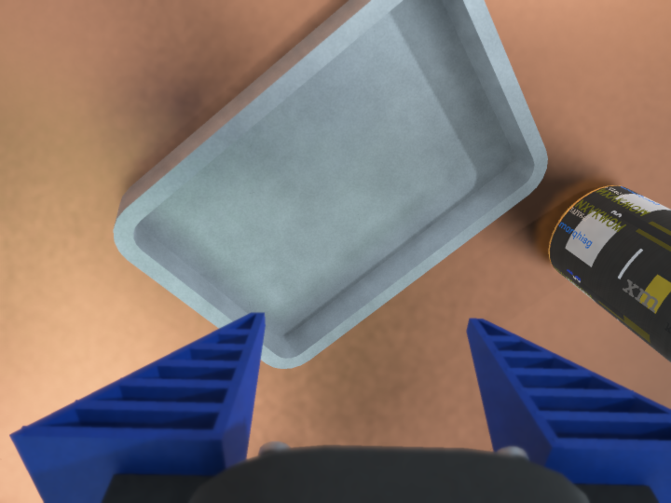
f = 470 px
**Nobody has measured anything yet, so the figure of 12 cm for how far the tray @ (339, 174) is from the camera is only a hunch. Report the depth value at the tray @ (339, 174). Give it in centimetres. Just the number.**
19

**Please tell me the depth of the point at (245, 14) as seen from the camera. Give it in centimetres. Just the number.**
15

